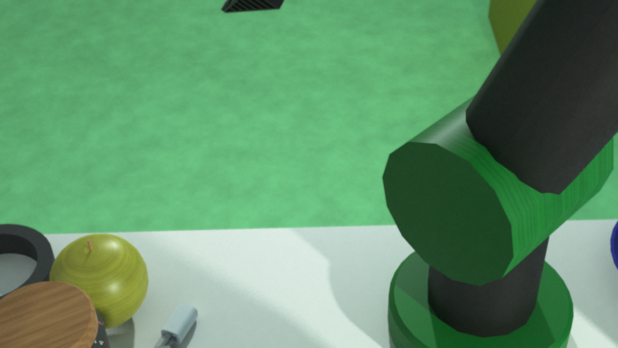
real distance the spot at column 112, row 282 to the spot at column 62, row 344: 5.1 in
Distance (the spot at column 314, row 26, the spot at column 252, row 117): 18.8 in
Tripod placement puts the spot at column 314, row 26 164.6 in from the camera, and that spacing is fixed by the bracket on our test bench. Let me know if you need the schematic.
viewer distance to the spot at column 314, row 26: 164.6 in
